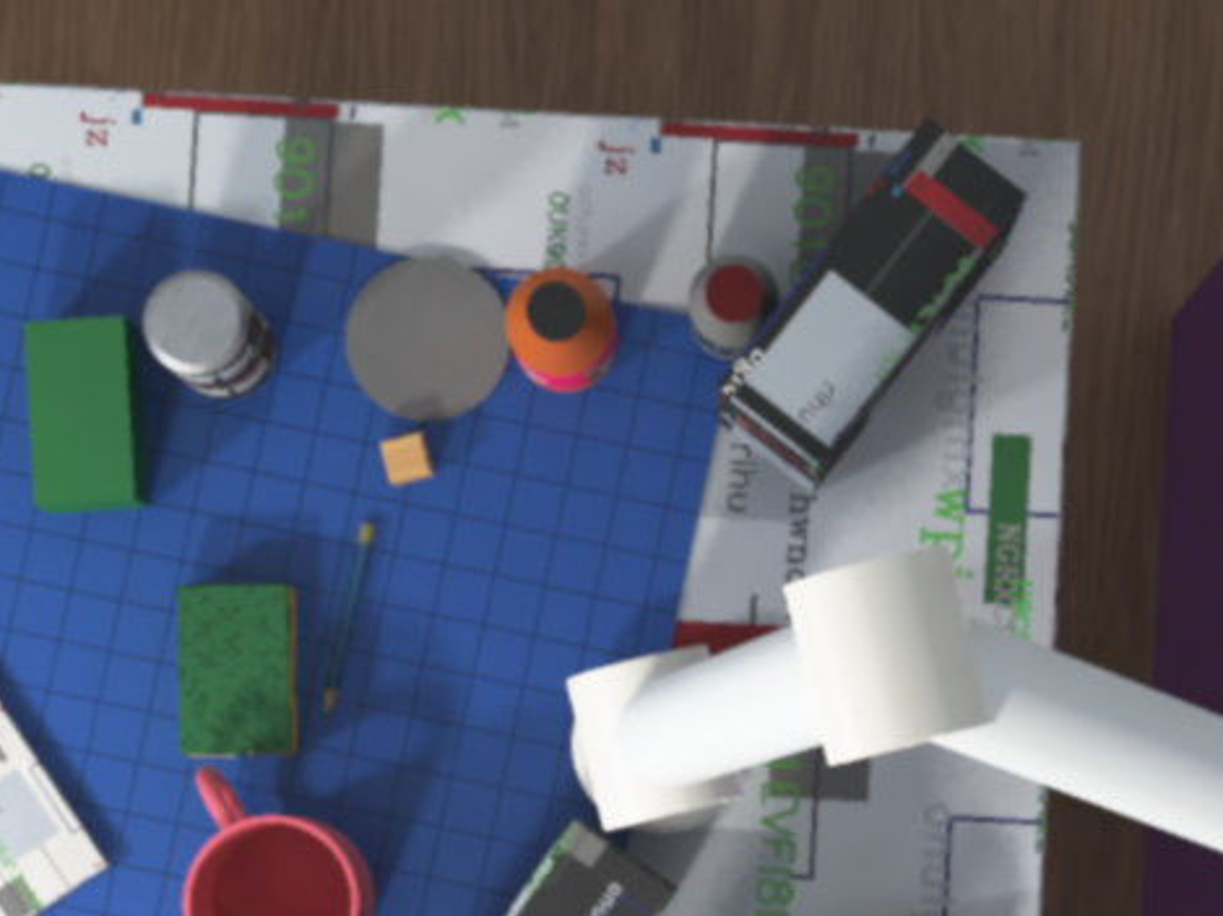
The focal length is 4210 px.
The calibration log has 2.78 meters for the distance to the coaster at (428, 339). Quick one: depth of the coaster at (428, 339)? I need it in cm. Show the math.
Depth ≈ 278.0 cm (given)
So the depth is 278.0 cm.
